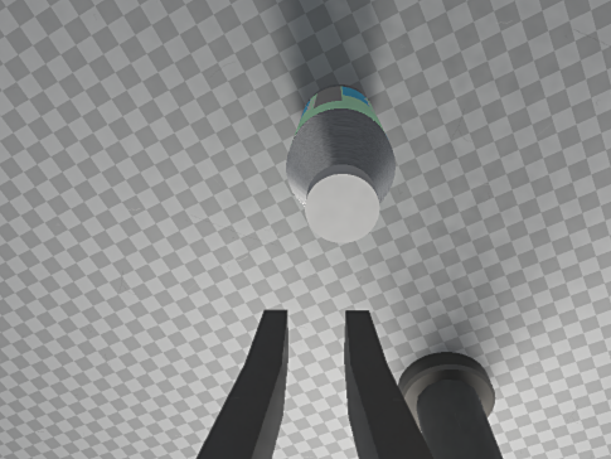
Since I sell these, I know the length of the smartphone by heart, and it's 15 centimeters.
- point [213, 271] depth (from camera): 41 centimeters.
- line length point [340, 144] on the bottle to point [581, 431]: 45 centimeters.
